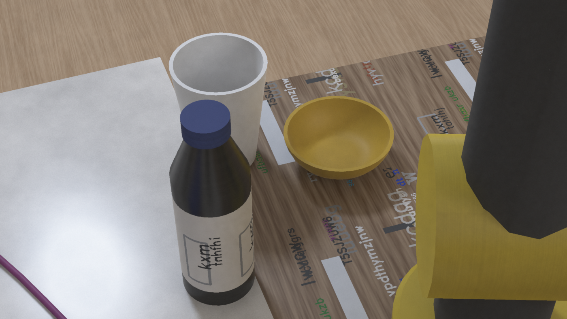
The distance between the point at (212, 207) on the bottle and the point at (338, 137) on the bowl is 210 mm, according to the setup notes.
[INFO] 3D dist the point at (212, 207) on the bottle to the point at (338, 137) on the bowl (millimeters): 210
